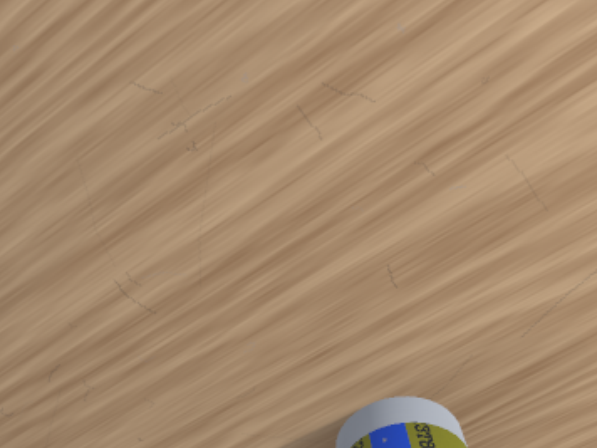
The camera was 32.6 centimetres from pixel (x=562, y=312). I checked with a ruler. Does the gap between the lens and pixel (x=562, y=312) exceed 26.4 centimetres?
yes
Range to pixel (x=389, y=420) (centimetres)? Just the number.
32.9
